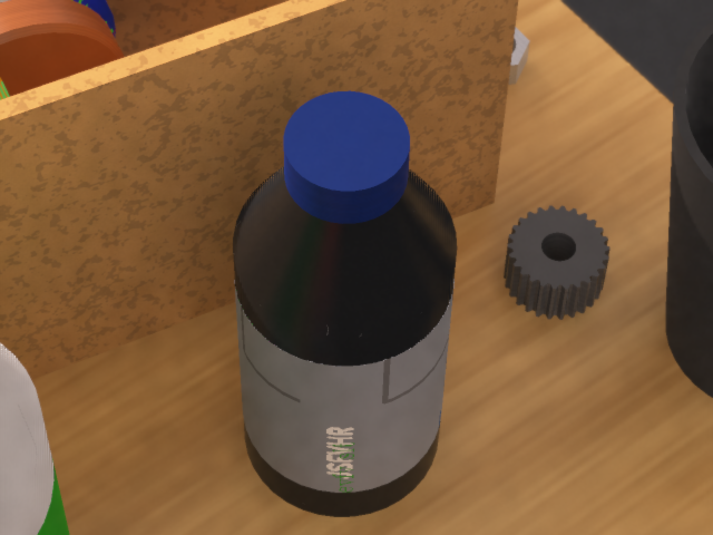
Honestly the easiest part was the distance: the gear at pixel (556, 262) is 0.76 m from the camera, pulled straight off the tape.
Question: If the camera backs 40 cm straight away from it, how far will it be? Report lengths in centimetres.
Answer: 116 cm

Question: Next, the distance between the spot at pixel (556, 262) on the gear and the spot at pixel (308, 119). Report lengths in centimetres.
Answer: 18.4 cm

